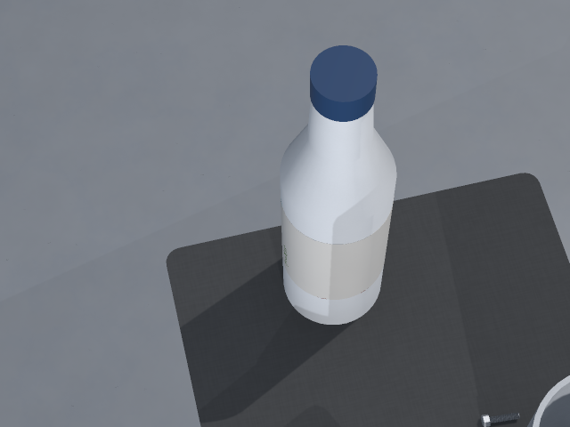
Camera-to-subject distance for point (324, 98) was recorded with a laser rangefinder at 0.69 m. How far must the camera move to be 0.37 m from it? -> 0.32 m
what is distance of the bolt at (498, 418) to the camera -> about 0.901 m
